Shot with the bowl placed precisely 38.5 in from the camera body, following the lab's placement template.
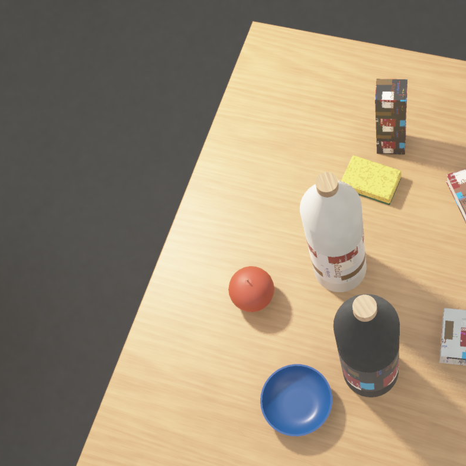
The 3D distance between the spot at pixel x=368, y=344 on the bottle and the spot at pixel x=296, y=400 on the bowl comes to 8.2 in.
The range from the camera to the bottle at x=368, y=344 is 31.5 in.
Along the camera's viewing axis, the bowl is 38.5 in out.
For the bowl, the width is 3.3 in.
